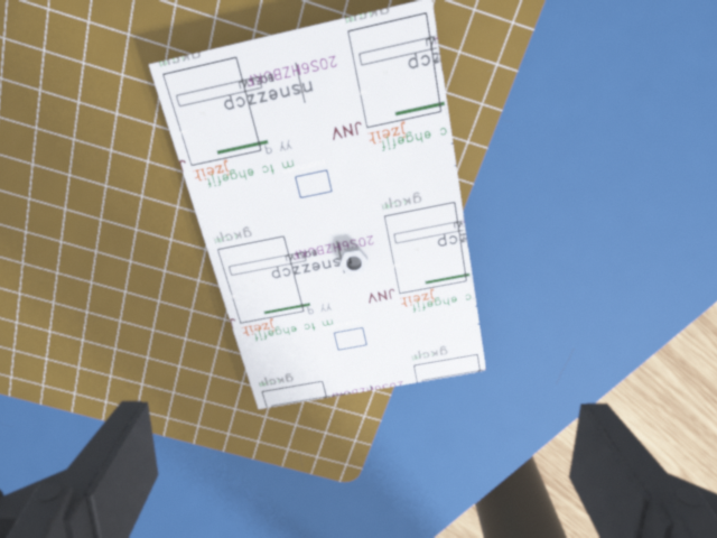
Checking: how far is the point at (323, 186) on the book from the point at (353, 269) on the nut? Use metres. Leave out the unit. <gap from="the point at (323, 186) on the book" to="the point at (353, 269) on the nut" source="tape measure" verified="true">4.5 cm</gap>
0.045

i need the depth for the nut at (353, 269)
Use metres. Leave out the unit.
0.292

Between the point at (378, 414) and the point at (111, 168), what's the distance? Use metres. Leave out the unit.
0.204

